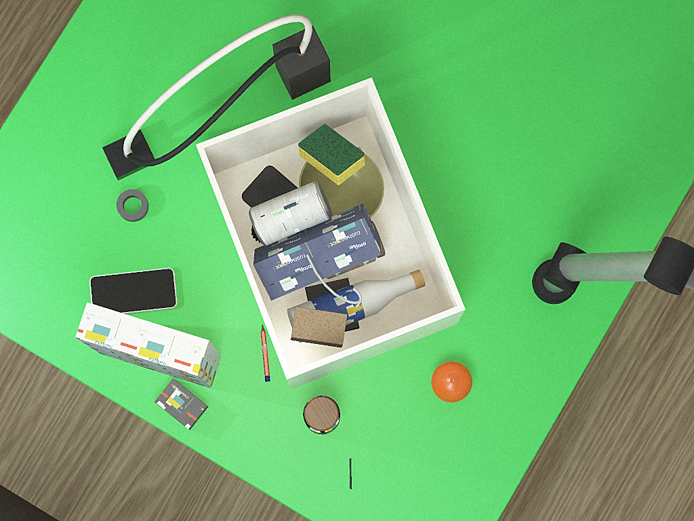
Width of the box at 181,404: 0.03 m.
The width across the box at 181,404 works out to 0.03 m.
